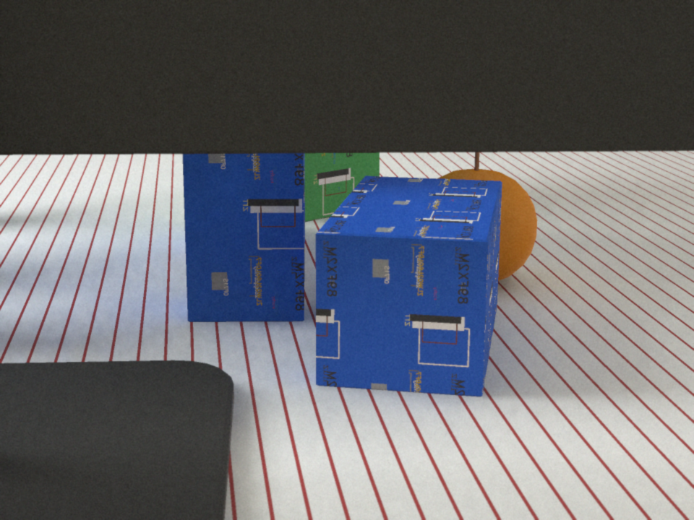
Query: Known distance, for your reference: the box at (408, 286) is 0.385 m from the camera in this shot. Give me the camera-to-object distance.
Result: 0.385 m
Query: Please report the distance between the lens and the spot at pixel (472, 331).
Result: 0.385 m
